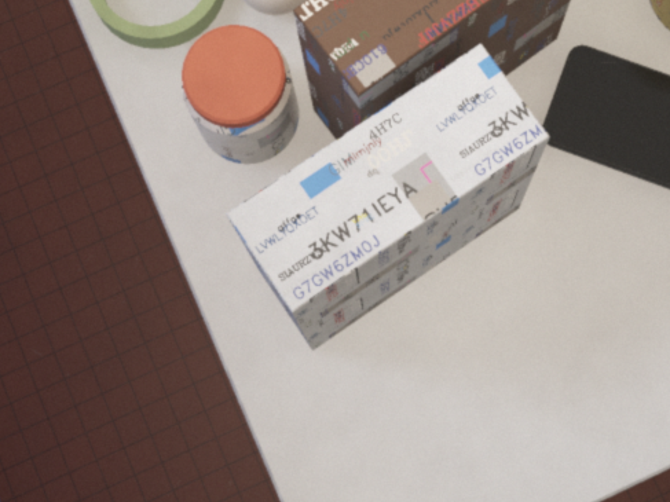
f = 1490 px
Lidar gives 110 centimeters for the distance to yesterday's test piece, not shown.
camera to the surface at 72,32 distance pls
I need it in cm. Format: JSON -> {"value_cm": 169.4}
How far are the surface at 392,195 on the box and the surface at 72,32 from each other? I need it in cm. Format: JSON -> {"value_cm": 99.9}
